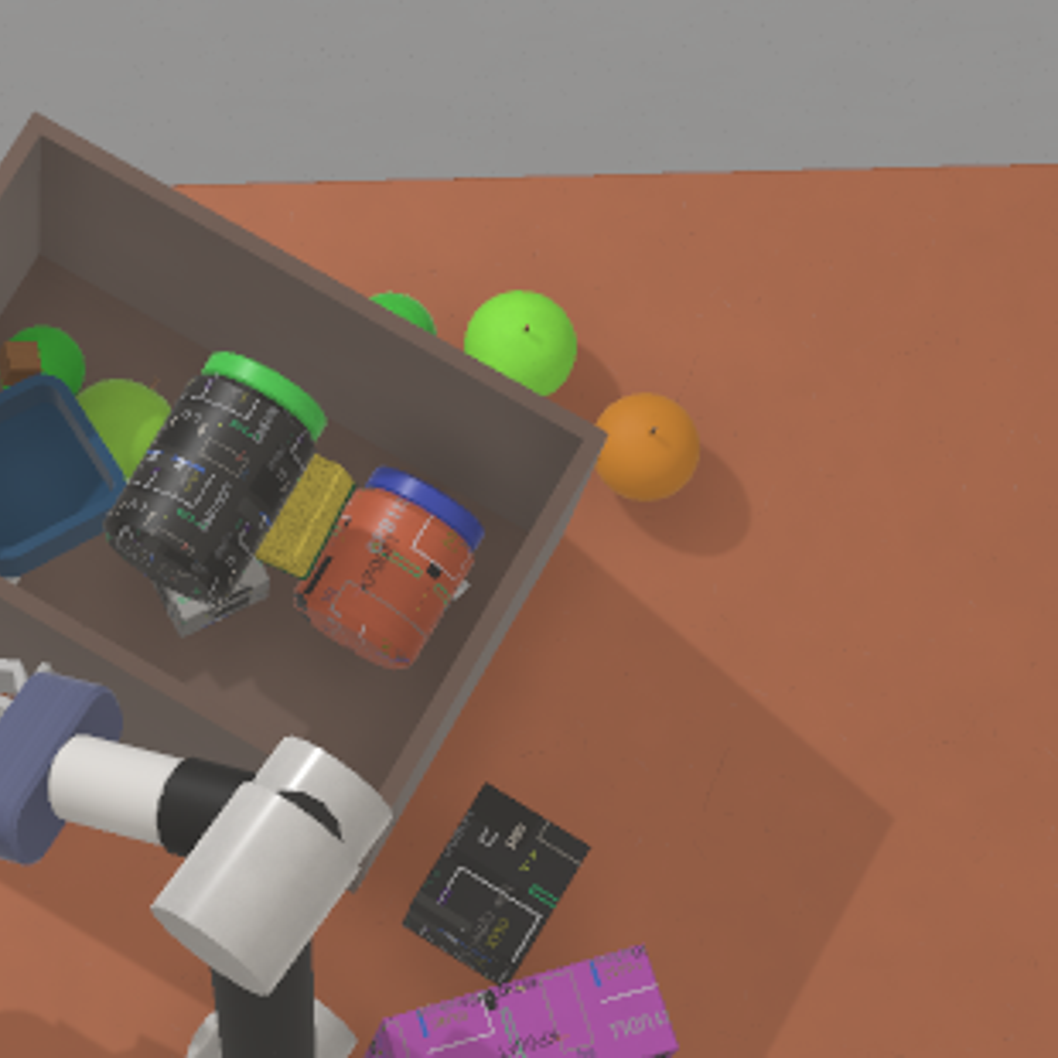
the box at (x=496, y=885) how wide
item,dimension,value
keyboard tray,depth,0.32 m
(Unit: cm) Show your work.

Distance from the camera ≈ 251.4 cm
Edge pixels: (444, 854), (549, 918)
Size in the image = √((549 − 444)² + (918 − 854)²) = 123 px
Focal length ≈ 4340 px
Actual size = distance from the camera × size in the image ÷ focal length = 251.4 × 123 ÷ 4340 = 7.1 cm
